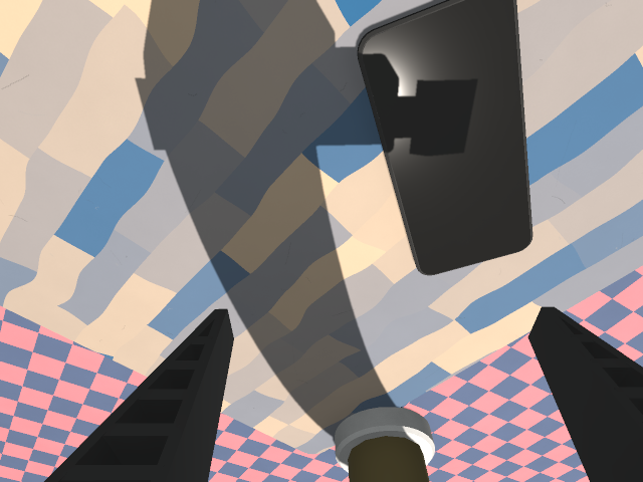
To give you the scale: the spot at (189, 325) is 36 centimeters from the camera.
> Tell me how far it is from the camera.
36 centimeters
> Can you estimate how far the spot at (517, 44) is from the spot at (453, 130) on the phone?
5.7 centimeters
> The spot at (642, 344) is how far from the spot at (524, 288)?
15.5 centimeters
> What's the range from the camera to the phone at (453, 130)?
25.1 centimeters
